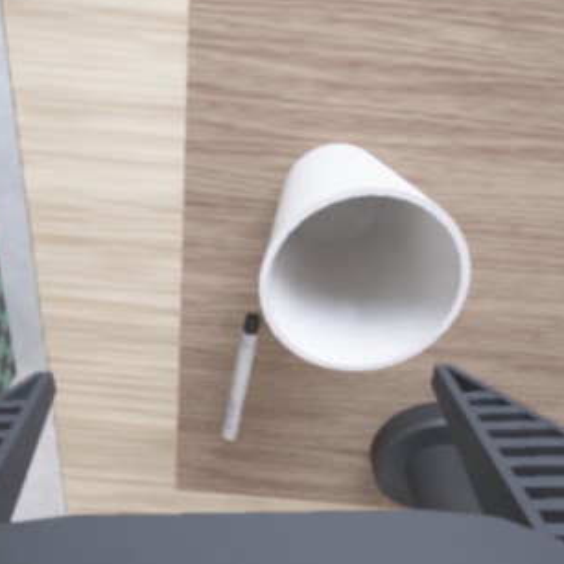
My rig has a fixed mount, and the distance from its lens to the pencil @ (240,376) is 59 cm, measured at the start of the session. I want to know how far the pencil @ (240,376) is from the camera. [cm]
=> 59 cm
